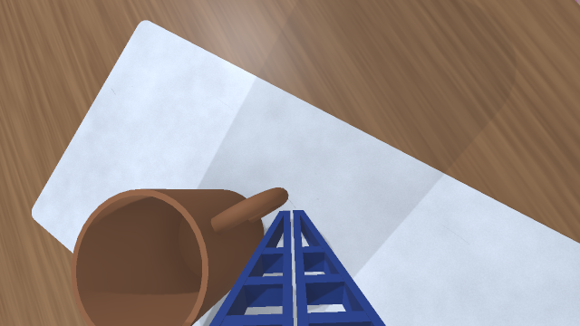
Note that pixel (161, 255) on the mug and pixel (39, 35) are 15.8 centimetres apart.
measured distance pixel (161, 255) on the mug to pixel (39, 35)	15.8 centimetres
